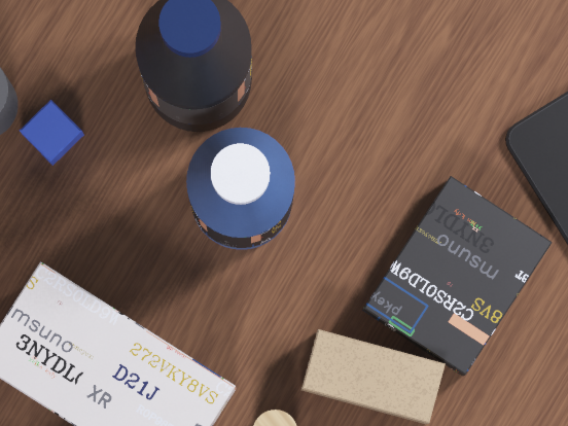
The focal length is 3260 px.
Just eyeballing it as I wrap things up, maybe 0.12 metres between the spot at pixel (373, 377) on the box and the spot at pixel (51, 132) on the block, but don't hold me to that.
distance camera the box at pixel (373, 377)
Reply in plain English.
The box at pixel (373, 377) is at a depth of 1.77 metres.
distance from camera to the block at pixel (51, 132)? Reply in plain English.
The distance from the camera to the block at pixel (51, 132) is 1.79 metres.
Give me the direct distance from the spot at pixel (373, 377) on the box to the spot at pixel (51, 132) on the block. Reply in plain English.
Taking depth into account, the spot at pixel (373, 377) on the box and the spot at pixel (51, 132) on the block are 0.22 metres apart.
